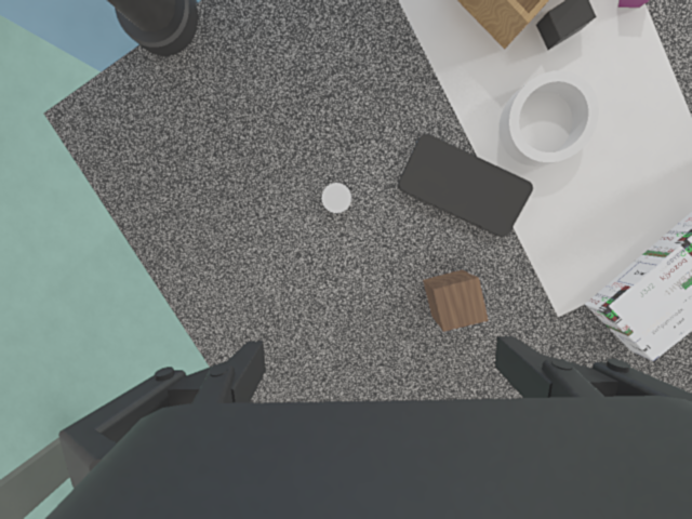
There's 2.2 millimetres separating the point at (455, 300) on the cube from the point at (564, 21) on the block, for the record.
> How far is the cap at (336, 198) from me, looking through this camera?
349 millimetres.
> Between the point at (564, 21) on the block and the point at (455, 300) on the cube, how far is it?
Roughly 326 millimetres. The 2.2 millimetres figure must have the wrong number or unit.
